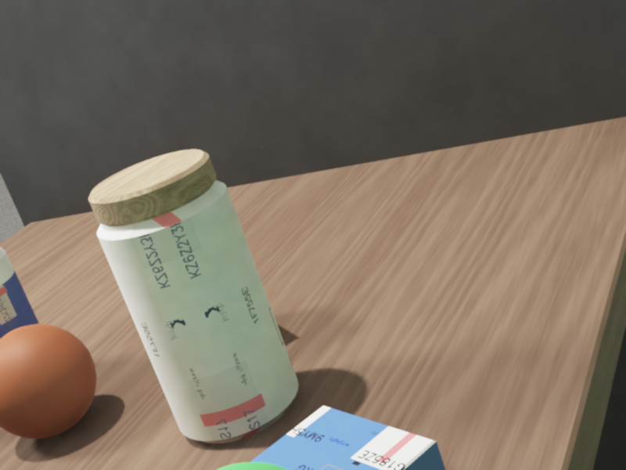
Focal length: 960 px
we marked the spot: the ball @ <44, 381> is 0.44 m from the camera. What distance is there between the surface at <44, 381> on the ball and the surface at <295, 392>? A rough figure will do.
0.12 m

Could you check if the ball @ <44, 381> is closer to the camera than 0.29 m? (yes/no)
no

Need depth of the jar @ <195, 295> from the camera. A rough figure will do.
0.38 m

